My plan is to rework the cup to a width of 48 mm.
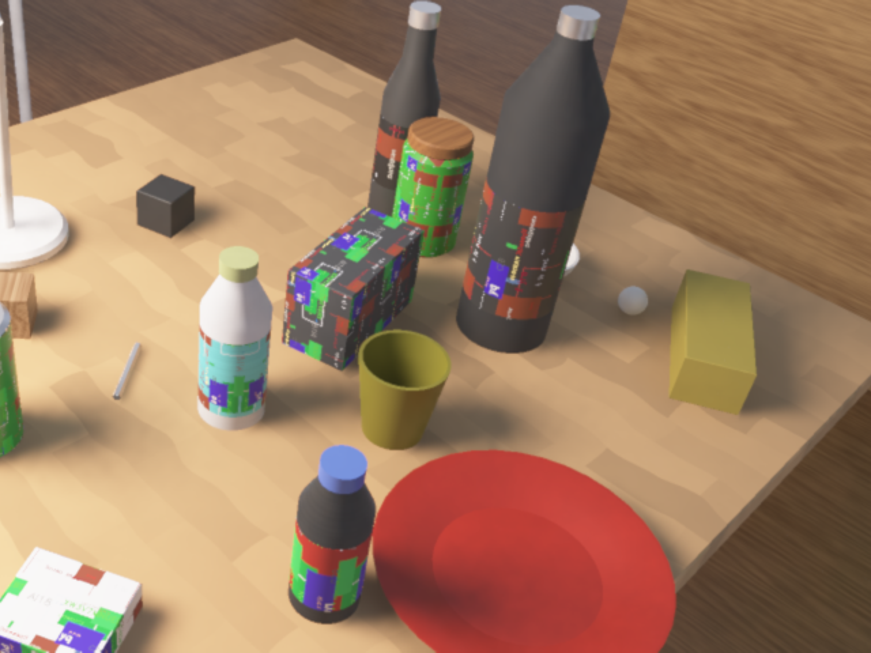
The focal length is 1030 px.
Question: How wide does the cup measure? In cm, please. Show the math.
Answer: Distance from the camera ≈ 80.8 cm
Endpoints: (359, 390), (441, 390)
Apparent span = 441 − 359 = 82 px
Real span = distance from the camera × apparent span ÷ focal length = 80.8 × 82 ÷ 1030 = 6.4 cm
